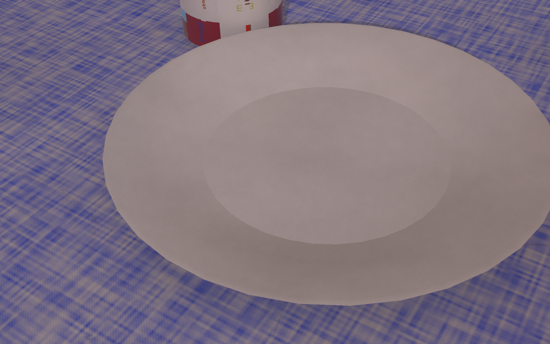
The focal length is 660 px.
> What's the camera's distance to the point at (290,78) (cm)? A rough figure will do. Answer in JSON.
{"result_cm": 39}
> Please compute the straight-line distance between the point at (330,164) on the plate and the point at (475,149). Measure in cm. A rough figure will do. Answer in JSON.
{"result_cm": 7}
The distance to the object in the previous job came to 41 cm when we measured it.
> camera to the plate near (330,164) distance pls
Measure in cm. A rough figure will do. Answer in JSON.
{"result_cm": 33}
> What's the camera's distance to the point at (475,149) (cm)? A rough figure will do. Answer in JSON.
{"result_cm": 33}
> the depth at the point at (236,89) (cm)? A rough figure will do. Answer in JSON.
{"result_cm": 38}
